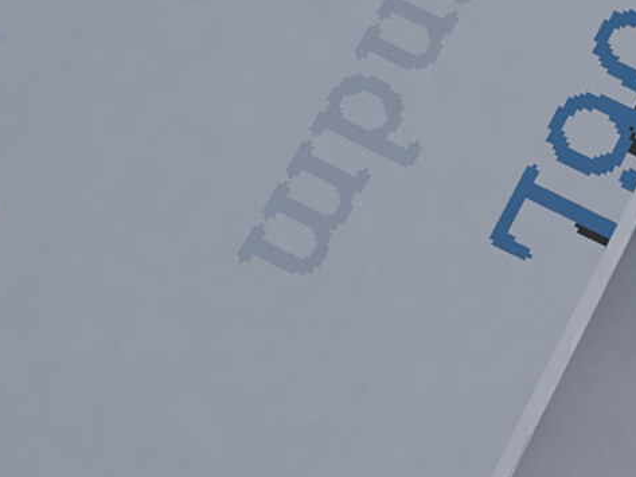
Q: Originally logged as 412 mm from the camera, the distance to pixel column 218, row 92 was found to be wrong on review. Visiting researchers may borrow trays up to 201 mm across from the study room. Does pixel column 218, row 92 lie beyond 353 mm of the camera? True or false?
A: False
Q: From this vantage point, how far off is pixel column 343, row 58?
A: 123 mm
